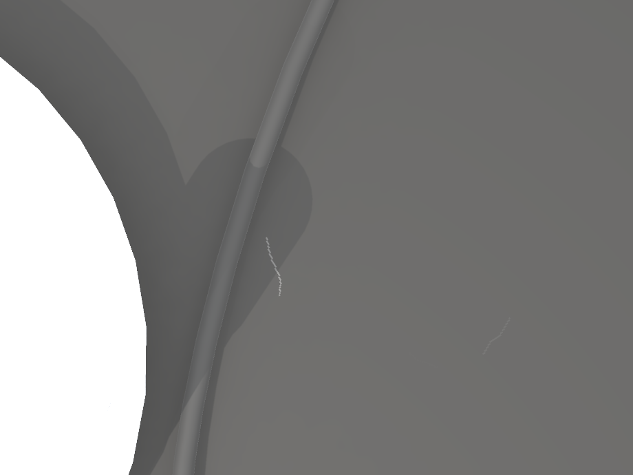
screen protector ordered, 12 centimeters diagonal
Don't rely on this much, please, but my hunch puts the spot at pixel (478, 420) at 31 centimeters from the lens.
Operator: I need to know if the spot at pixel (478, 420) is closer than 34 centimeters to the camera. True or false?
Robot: False.
